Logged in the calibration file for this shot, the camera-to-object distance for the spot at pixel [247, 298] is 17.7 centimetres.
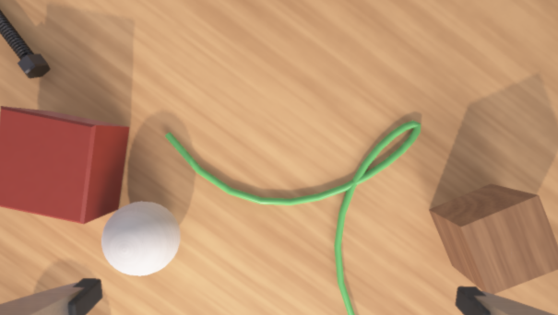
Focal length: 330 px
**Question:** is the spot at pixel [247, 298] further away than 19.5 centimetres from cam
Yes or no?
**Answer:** No.

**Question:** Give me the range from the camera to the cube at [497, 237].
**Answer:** 13.7 centimetres.

